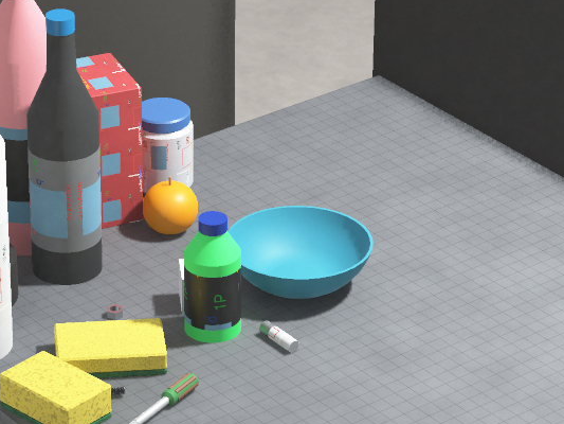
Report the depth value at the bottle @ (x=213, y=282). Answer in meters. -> About 2.99 m.
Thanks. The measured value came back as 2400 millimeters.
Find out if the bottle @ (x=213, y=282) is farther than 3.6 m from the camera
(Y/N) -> N.
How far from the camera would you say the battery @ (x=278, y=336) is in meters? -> About 2.42 m.
